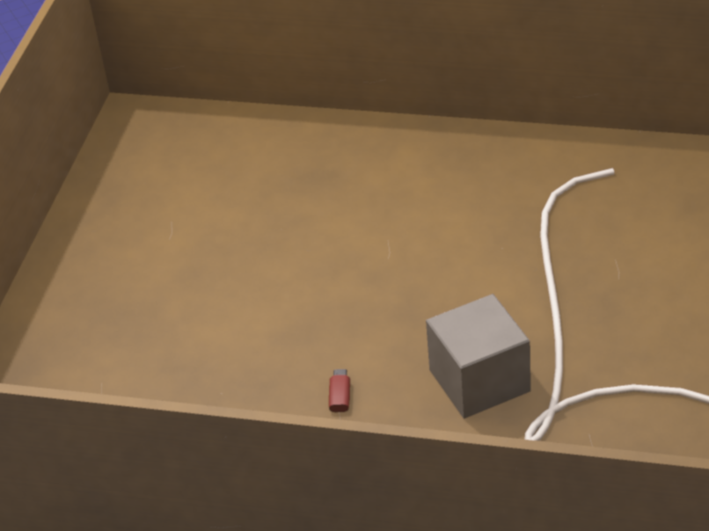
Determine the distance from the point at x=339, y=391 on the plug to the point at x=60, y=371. 17.6 centimeters
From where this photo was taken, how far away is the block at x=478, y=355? 97.1 centimeters
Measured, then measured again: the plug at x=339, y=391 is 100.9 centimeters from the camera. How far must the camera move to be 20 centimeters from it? 80.9 centimeters
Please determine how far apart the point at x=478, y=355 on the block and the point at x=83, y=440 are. 22.9 centimeters
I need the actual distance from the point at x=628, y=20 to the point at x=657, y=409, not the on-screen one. 27.4 centimeters
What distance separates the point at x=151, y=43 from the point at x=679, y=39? 37 centimeters
